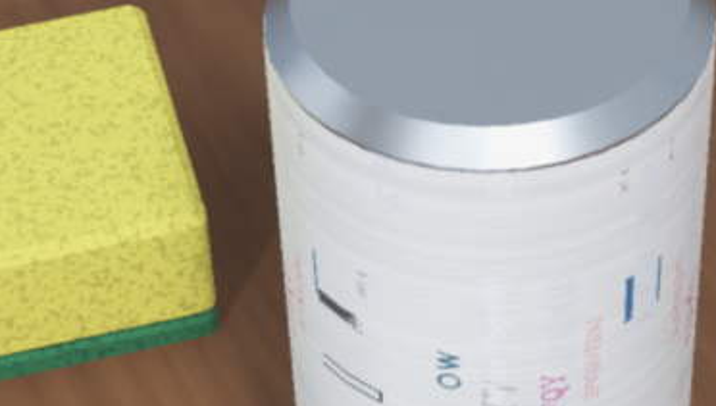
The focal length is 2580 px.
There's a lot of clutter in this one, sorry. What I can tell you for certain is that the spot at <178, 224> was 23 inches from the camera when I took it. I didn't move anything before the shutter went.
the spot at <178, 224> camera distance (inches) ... 23
